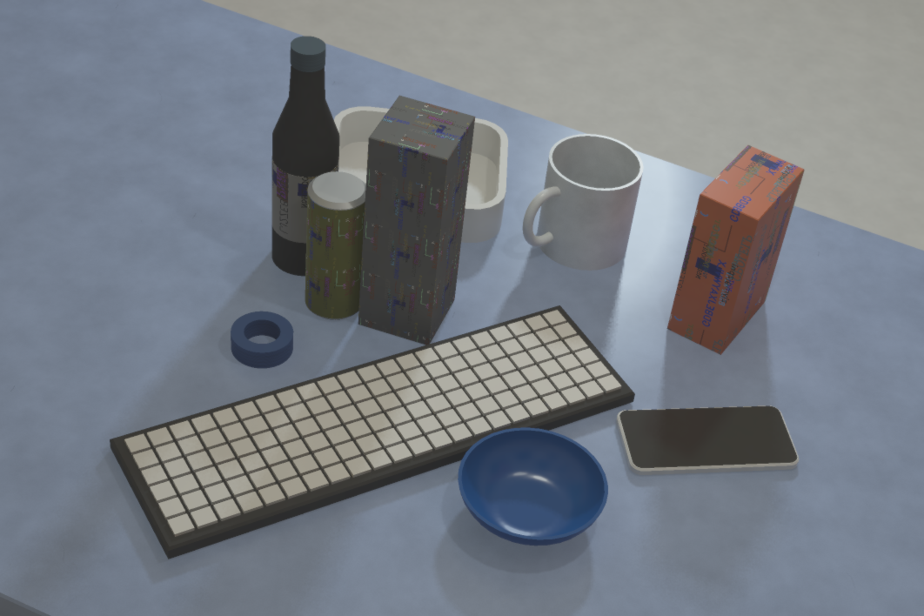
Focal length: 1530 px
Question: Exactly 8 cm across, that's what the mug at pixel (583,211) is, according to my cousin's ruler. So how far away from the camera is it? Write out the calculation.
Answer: Physical span = 8.0 cm (as stated)
Endpoints: (540, 192), (633, 211)
Span in the image = sqrt((633 - 540)^2 + (211 - 192)^2) = 95 px
Depth = focal length * physical span / span in the image = 1530 * 8.0 / 95 = 128.8 cm
